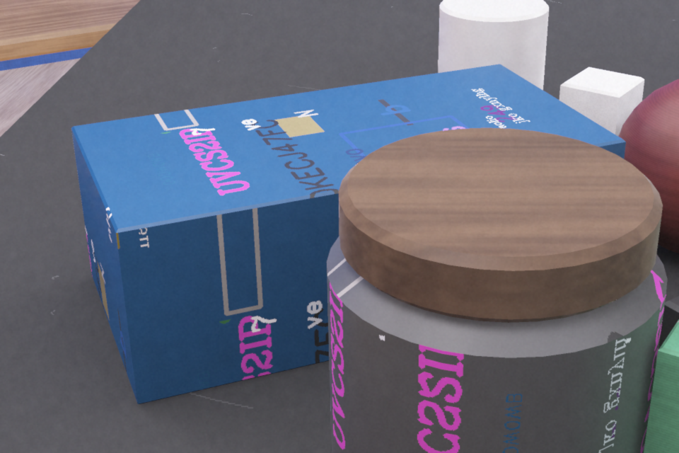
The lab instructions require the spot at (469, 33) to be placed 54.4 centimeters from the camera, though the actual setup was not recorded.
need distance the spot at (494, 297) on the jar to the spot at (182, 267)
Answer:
about 12.6 centimeters
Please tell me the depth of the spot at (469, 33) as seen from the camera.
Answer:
about 44.7 centimeters
